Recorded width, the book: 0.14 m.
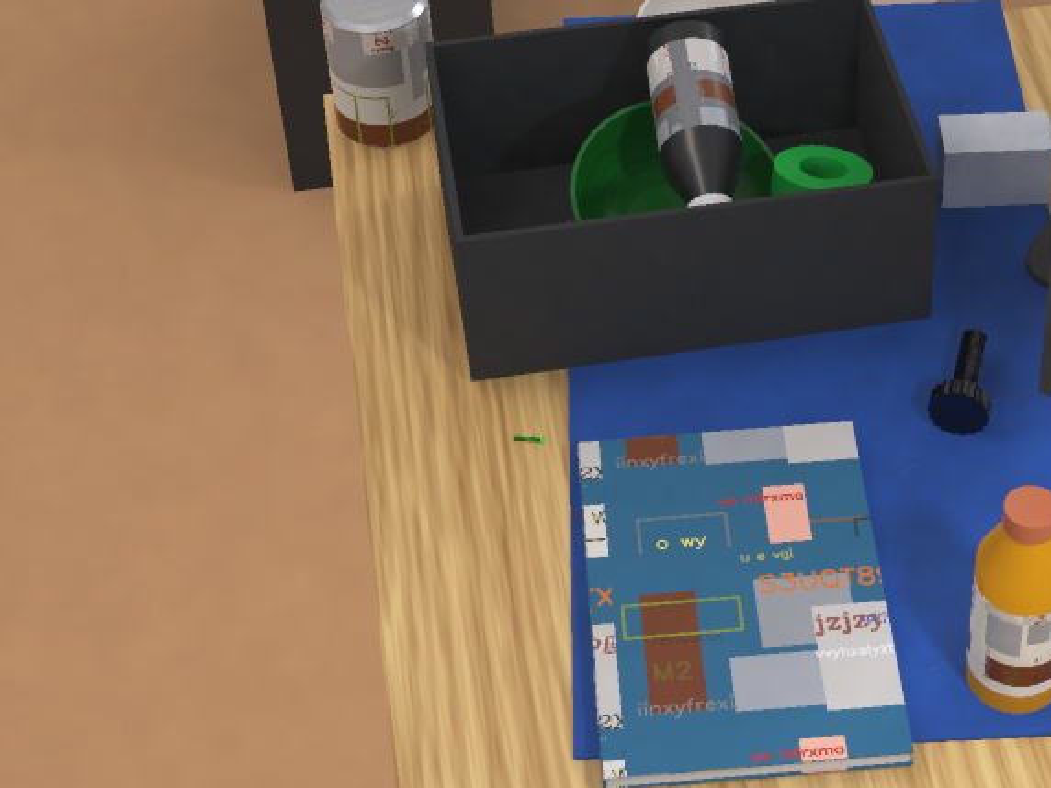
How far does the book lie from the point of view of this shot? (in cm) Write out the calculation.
Actual size = 14.0 cm (from the question)
Edges: (590, 617), (883, 592)
Size in the image = √((883 - 590)² + (617 - 592)²) = 294 px
Focal length ≈ 2490 px
Depth = focal length × actual size / size in the image = 2490 × 14.0 / 294 = 118.6 cm
